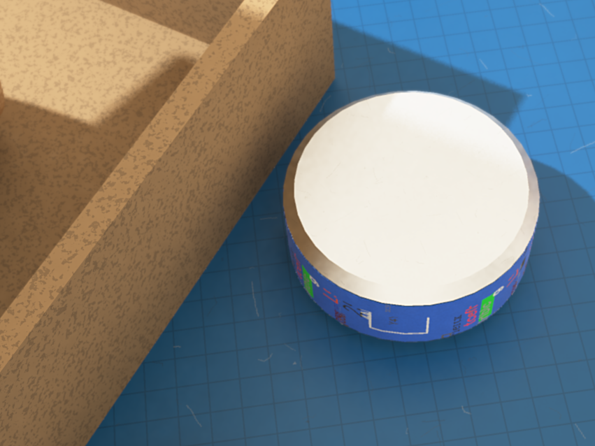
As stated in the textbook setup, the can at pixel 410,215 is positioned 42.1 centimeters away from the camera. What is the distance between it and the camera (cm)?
42.1
